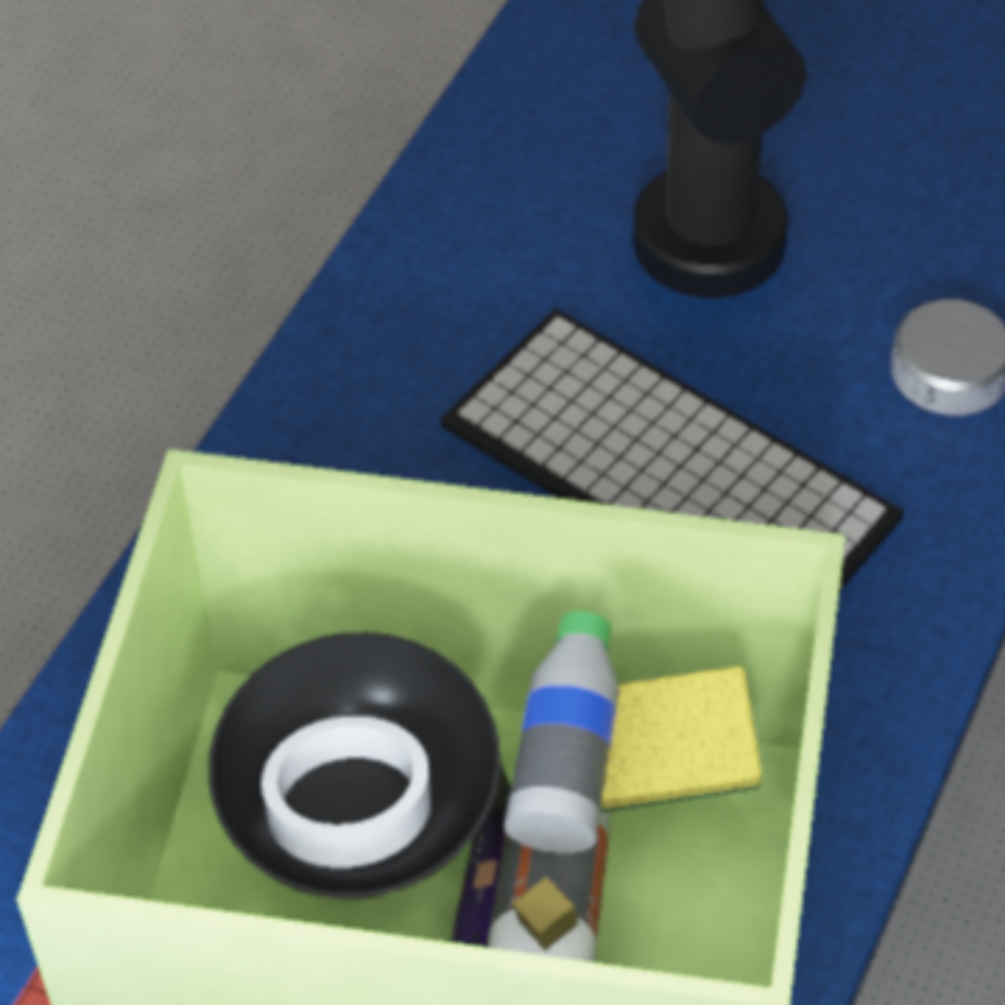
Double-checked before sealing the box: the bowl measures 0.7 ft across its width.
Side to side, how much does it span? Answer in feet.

0.7 ft

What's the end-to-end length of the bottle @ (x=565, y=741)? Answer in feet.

0.6 ft

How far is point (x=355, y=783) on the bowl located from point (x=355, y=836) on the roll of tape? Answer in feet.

0.3 ft

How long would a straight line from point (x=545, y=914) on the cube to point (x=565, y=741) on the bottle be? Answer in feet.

0.4 ft

